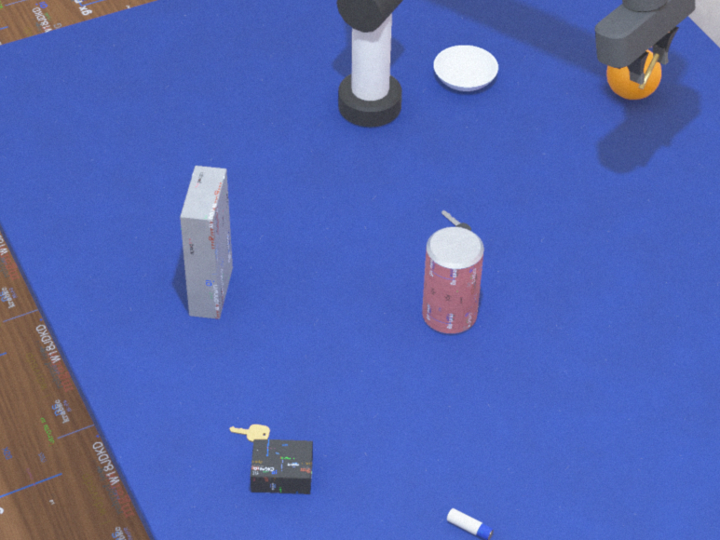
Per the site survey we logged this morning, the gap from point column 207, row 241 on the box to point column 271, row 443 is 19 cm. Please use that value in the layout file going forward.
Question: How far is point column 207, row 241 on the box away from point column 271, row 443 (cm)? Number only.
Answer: 19

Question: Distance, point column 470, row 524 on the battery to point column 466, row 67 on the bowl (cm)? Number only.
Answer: 59

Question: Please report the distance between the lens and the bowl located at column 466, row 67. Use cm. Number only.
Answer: 177

